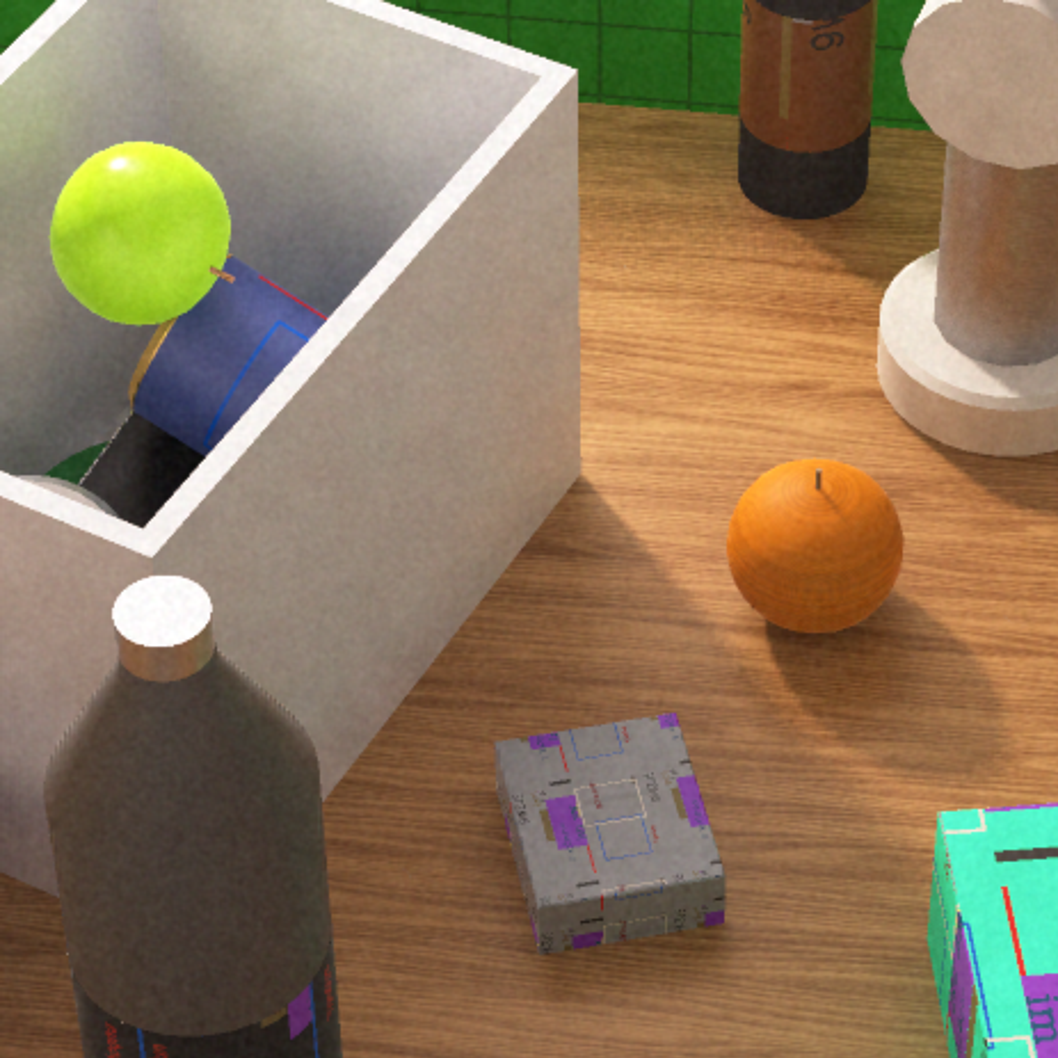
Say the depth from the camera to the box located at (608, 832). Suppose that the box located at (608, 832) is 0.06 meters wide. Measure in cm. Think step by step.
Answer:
True size: about 6.0 cm, as given
Edges: (513, 849), (707, 815)
Size in pixels = sqrt((707 - 513)^2 + (849 - 815)^2) = 197 px
Focal length: about 4060 px
Distance = focal length * true size / size in pixels = 4060 * 6.0 / 197 = 123.7 cm
